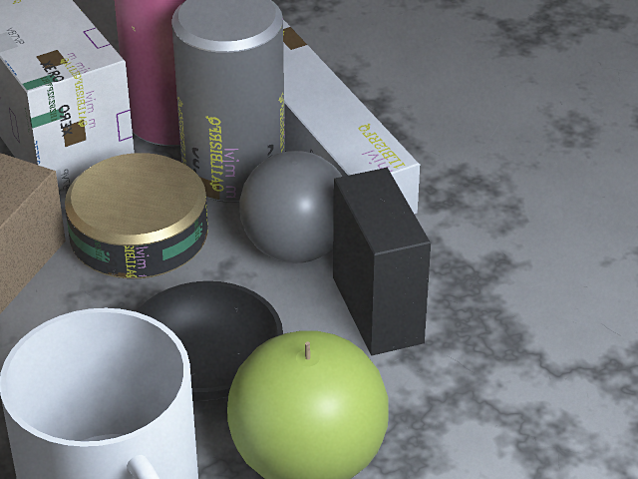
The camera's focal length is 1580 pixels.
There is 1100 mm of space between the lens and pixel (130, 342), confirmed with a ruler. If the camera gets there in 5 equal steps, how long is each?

220 mm

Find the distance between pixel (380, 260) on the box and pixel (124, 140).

about 325 mm

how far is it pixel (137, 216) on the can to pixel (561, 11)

about 542 mm

